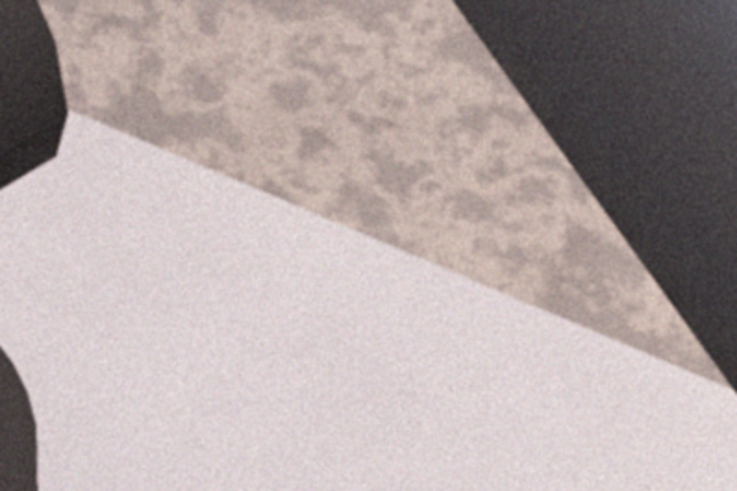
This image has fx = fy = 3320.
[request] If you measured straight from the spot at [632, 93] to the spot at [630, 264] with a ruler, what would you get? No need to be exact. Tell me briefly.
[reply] They're about 1.54 m apart.
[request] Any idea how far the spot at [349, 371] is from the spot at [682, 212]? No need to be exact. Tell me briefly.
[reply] approx 0.53 m
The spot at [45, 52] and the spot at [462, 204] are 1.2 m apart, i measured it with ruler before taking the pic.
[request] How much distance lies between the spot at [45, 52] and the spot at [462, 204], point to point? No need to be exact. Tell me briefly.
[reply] It comes to 1.2 m.
